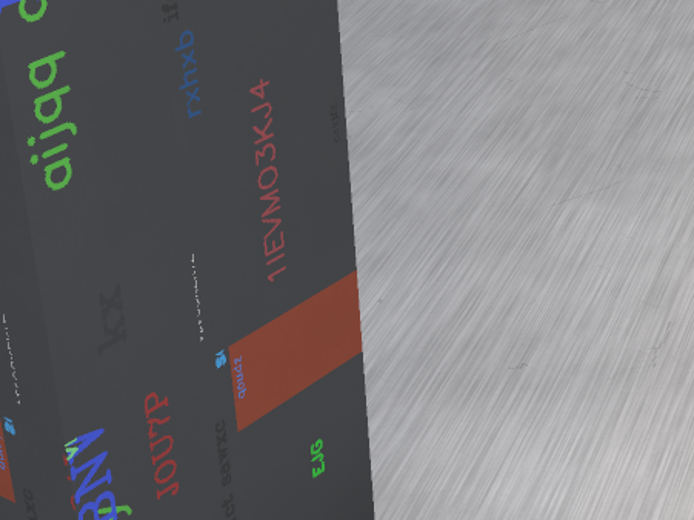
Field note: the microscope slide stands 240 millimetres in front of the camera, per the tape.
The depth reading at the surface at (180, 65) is 314 millimetres.
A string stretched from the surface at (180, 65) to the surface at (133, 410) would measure 67 millimetres.
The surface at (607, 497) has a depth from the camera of 416 millimetres.
